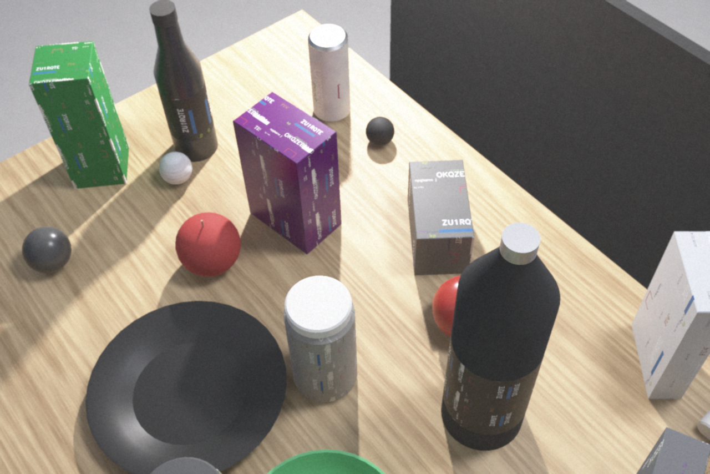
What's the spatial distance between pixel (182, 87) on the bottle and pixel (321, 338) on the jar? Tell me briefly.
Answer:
It comes to 403 mm.
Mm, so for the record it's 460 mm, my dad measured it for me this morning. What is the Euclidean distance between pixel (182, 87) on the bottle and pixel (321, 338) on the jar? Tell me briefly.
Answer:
It's 460 mm, as stated.
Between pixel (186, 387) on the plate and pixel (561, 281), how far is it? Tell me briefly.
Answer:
520 mm
